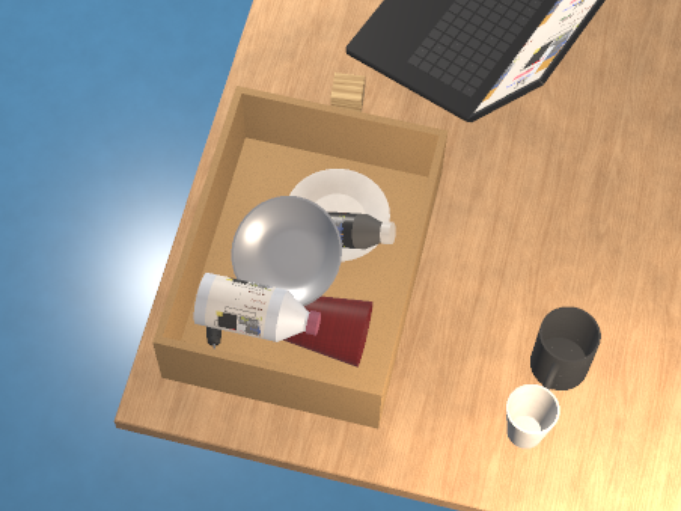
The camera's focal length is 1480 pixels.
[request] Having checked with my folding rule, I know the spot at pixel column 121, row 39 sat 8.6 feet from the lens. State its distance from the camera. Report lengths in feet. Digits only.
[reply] 8.6
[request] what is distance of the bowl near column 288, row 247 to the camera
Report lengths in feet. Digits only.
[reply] 5.1
